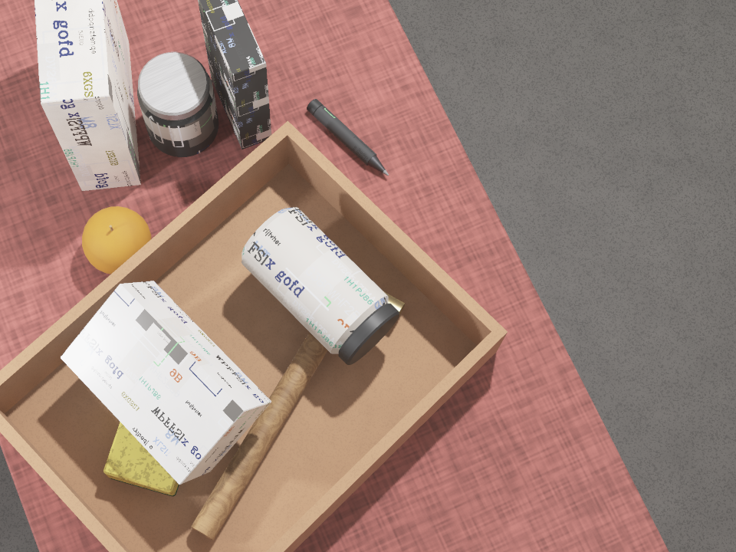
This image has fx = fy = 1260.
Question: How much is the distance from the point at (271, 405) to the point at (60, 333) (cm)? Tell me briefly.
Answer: That's roughly 20.8 centimetres.

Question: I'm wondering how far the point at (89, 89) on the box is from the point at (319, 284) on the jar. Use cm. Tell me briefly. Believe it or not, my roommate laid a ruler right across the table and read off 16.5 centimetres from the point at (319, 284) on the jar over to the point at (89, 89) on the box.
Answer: Straight line: 16.5 centimetres.

